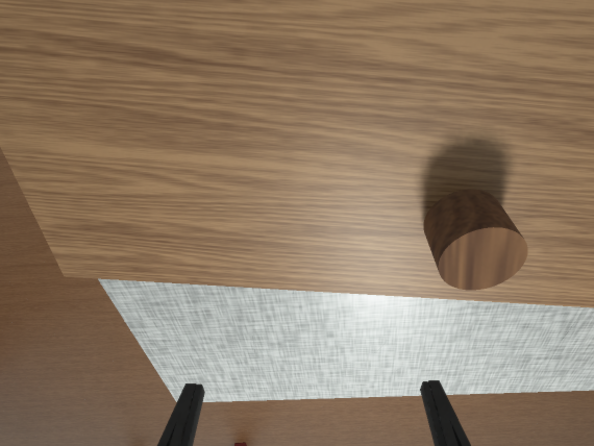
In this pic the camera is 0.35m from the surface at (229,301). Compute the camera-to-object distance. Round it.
0.35m.
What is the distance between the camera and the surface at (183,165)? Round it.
Around 0.26m.
